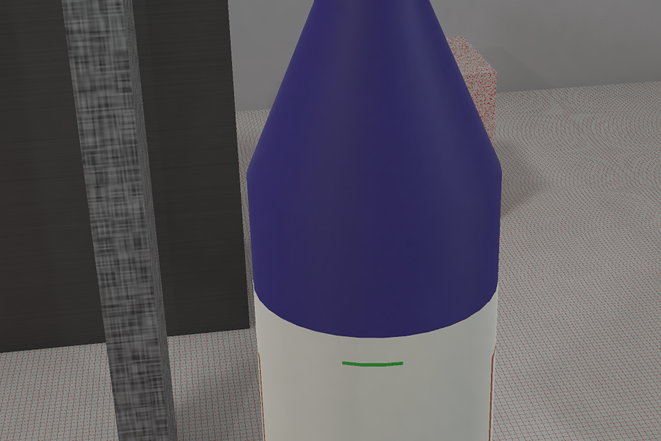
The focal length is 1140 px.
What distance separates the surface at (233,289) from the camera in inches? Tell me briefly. Around 85.9 inches.
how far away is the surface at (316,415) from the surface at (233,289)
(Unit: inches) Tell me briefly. Roughly 73.1 inches in a straight line.
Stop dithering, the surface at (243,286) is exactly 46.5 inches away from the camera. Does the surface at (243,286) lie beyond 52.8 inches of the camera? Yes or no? No.
